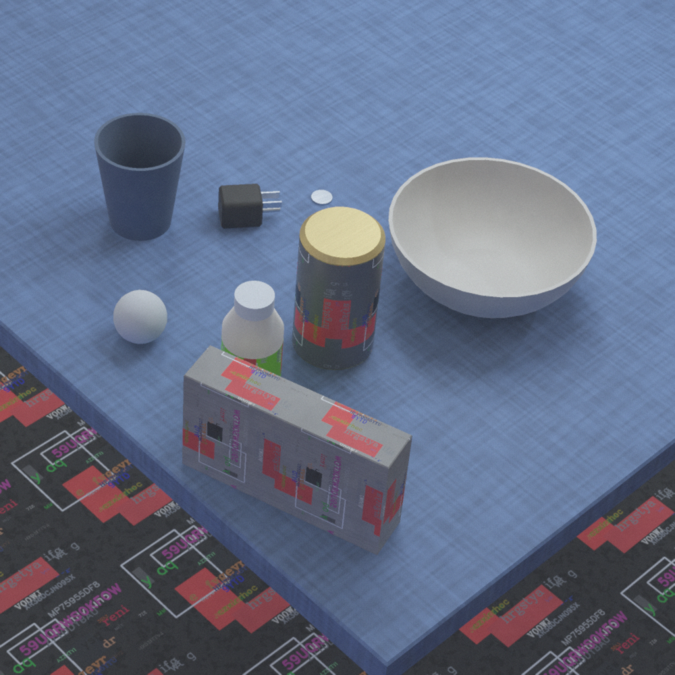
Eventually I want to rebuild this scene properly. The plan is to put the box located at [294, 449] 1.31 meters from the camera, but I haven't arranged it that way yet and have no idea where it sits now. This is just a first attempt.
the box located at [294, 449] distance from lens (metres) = 1.36
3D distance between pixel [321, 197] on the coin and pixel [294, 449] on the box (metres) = 0.37
